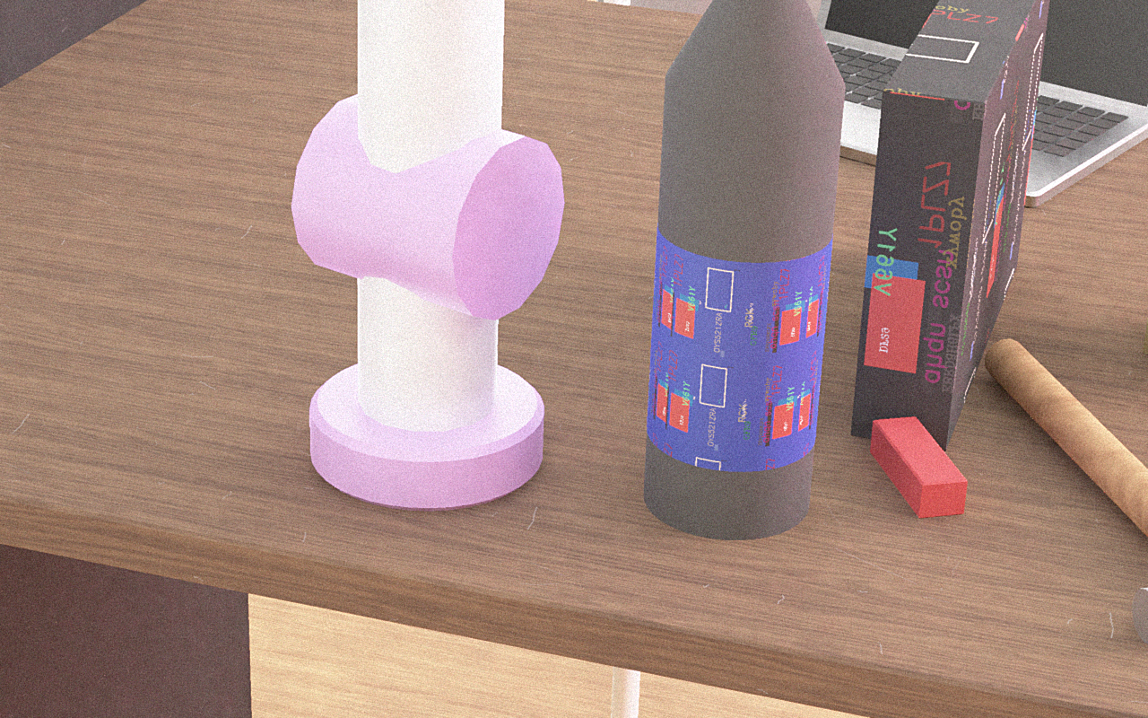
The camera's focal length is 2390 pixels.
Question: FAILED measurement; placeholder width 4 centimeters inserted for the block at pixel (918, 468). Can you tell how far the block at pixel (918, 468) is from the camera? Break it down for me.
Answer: Physical size ≈ 3.1 cm
Opposite edges: (894, 485), (941, 450)
Size in the image = √((941 - 894)² + (485 - 450)²) = 59 px
Depth = focal length · physical size / size in the image = 2390 · 3.1 / 59 = 125.6 cm
